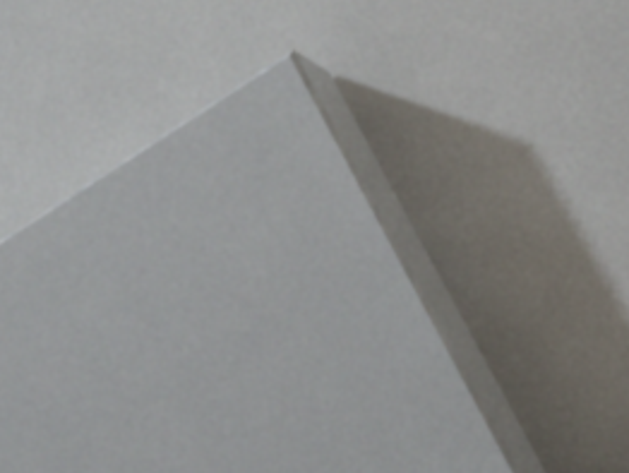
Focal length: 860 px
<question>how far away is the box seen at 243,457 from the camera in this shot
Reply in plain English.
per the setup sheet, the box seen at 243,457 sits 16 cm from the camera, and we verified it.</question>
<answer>You said it's 16 cm.</answer>
